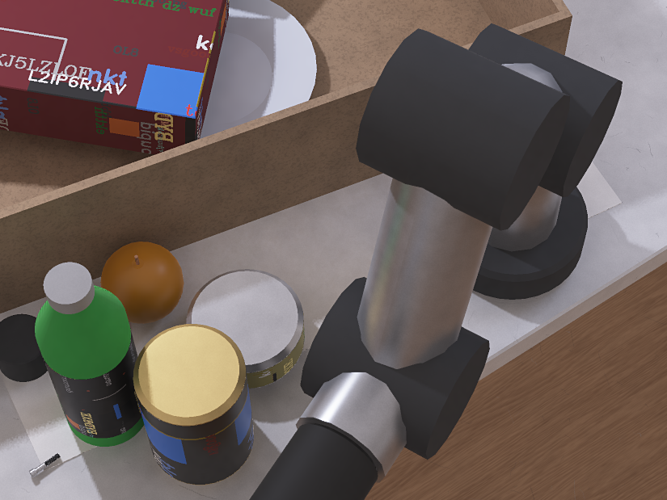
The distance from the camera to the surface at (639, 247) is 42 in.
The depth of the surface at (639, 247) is 42 in.
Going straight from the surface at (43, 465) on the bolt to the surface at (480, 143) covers 15.2 in.
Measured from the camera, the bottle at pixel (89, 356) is 35.1 in away.
